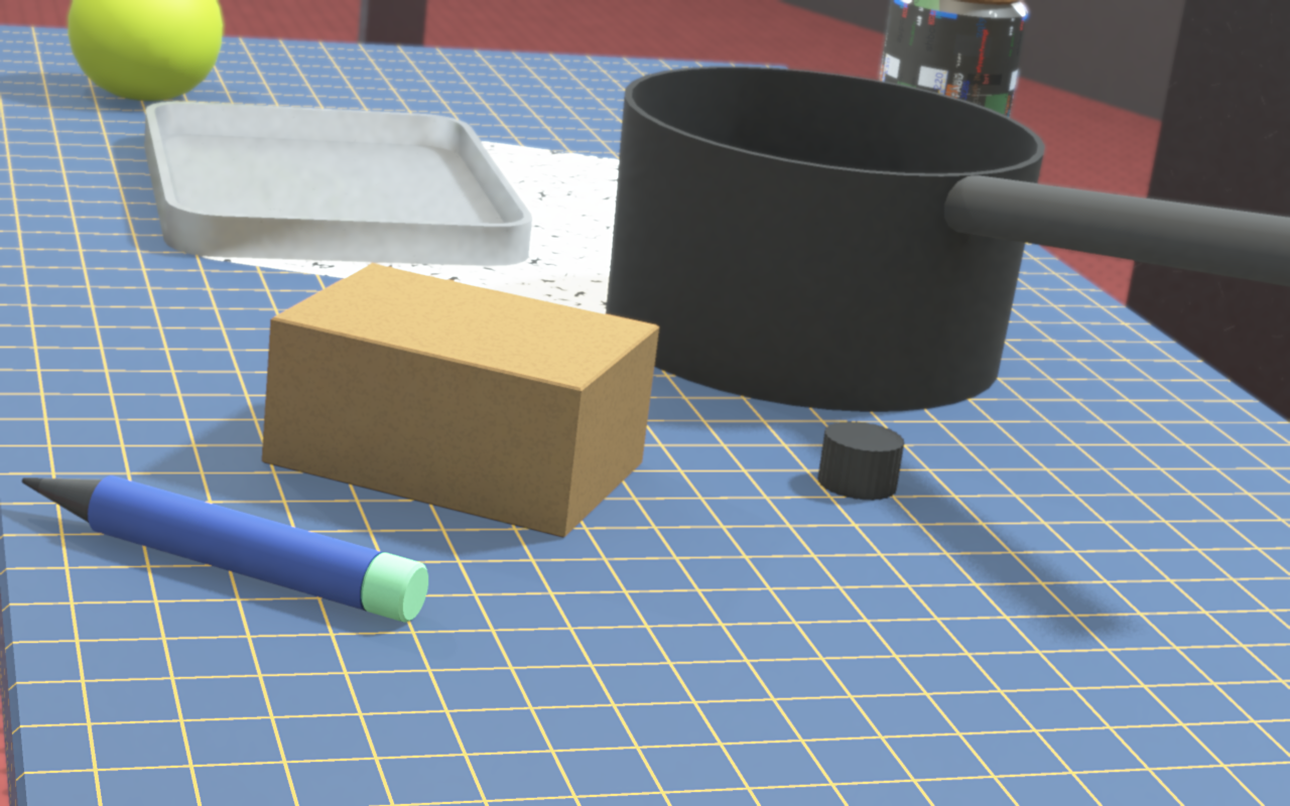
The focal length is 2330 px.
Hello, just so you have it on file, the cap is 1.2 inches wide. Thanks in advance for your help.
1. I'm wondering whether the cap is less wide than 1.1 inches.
No
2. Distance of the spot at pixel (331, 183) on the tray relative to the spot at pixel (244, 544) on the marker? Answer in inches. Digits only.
18.9
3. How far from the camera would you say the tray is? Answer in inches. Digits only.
47.7
